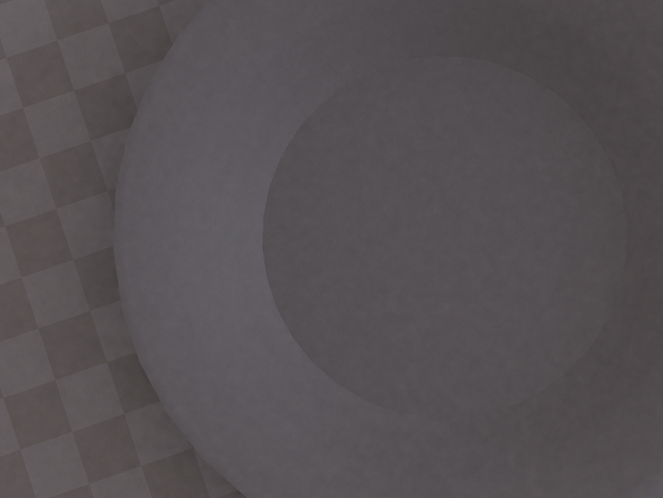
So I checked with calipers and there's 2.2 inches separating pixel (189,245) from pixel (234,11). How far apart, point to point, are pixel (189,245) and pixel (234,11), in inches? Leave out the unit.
2.2

